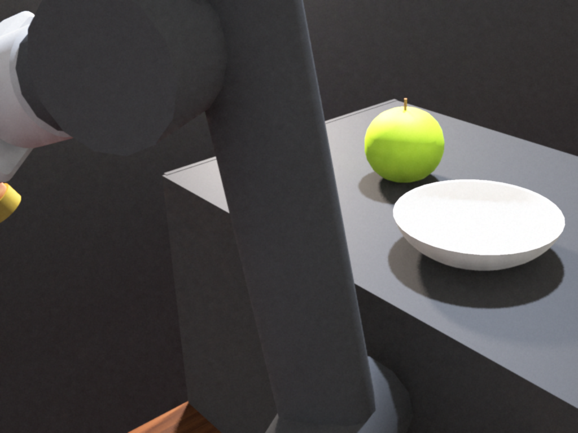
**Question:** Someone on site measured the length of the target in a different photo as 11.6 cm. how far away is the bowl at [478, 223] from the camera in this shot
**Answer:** approx. 61.9 cm

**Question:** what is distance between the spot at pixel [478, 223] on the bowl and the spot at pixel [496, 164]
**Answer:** approx. 13.2 cm

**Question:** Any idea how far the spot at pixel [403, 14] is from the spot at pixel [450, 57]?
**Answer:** approx. 14.3 cm

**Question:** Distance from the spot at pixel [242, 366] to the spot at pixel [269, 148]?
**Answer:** approx. 36.3 cm

